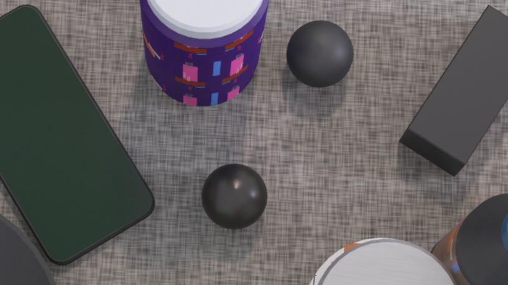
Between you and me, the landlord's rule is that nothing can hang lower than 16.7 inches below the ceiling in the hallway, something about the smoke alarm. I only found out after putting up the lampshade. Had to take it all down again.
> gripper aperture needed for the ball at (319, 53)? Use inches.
1.5
